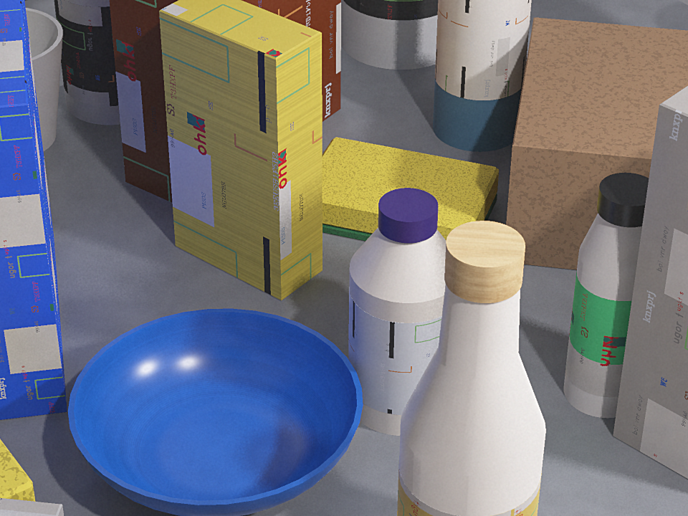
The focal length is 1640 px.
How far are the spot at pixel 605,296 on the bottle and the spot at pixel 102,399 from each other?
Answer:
Approx. 26.8 cm.
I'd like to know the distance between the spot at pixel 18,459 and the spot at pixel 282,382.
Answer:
Approx. 14.6 cm.
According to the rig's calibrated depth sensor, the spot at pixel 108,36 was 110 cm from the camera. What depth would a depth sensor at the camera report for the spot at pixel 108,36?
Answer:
110 cm.
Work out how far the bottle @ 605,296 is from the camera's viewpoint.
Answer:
Approx. 85.4 cm.
